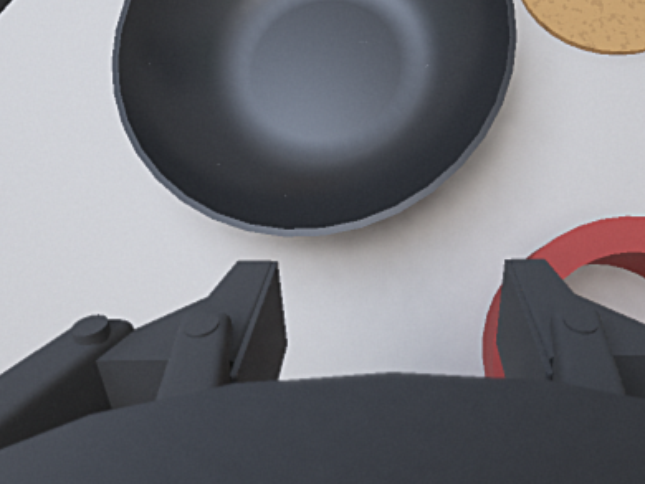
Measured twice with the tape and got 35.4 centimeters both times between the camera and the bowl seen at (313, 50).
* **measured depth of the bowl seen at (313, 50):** 35.4 centimeters.
